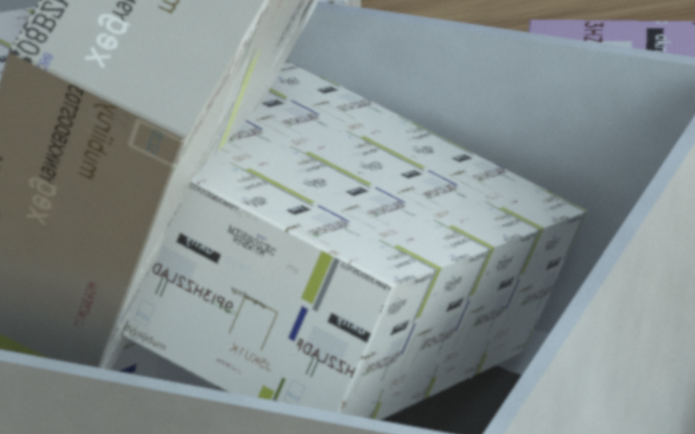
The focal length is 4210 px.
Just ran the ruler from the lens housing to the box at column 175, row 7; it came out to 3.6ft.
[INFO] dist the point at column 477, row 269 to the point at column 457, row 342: 0.1ft
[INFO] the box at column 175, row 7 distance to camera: 3.6ft
